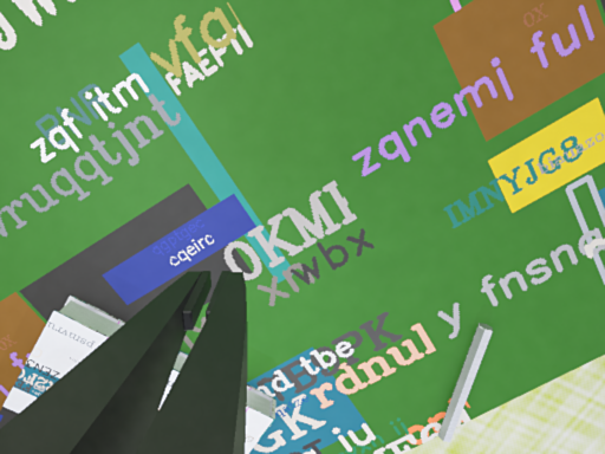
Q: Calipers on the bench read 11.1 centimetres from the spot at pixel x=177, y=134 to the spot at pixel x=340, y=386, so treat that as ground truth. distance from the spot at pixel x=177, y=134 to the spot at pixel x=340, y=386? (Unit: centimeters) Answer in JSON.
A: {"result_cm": 11.1}
